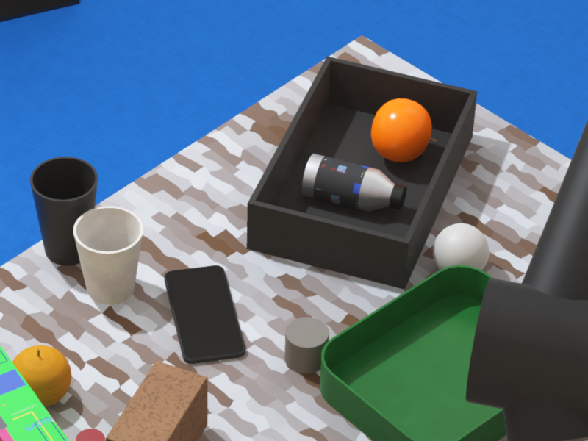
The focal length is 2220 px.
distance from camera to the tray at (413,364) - 8.4 feet.
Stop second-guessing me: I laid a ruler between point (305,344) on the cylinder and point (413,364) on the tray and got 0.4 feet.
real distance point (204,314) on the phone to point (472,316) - 1 foot.
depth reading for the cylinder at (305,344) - 7.6 feet.
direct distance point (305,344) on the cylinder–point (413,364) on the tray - 0.4 feet.
